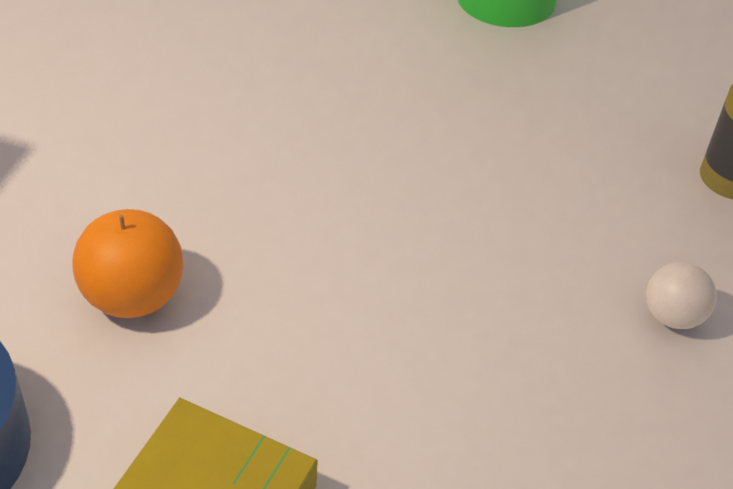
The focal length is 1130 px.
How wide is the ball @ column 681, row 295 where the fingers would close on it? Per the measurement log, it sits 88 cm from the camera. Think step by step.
Depth ≈ 88.0 cm (as stated)
Opposite edges: (646, 295), (716, 295)
Size in pixels = 716 − 646 = 70 px
Actual size = depth × size in pixels / focal length = 88.0 × 70 / 1130 = 5.5 cm
